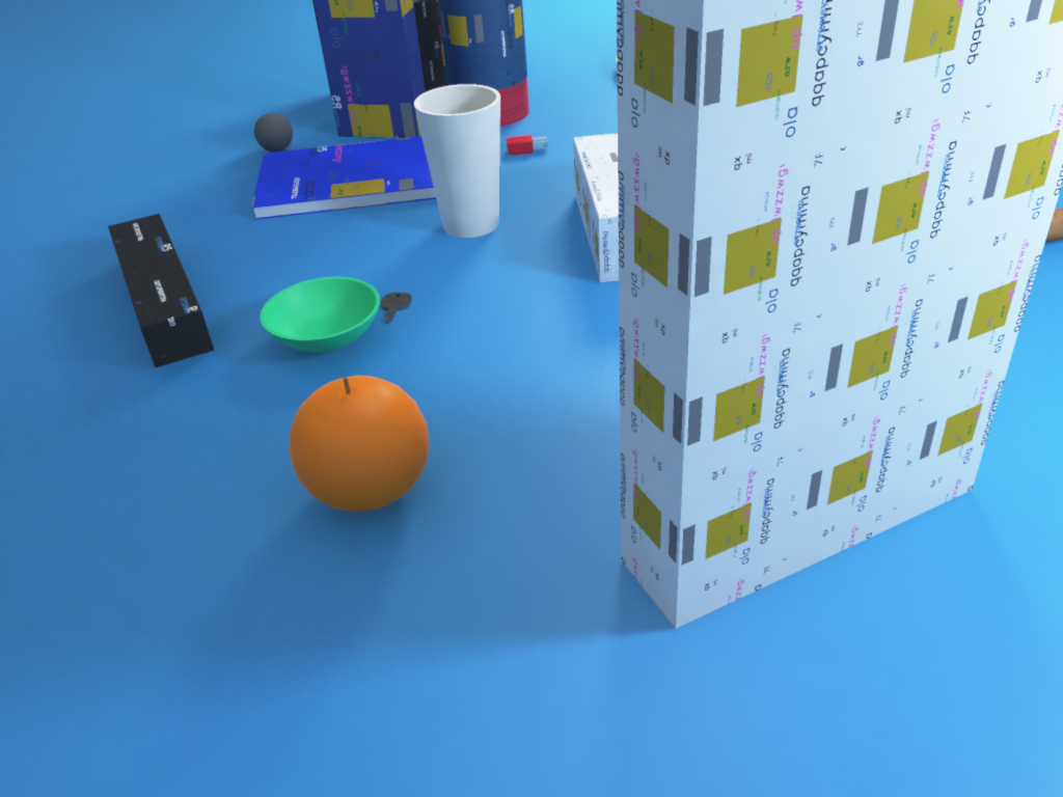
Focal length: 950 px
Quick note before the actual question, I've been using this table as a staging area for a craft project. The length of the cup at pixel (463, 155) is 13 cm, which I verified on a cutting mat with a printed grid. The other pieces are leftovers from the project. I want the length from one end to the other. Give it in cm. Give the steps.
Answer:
Actual size ≈ 13.0 cm (your figure)
No estimate is needed, so the answer is 13.0 cm.
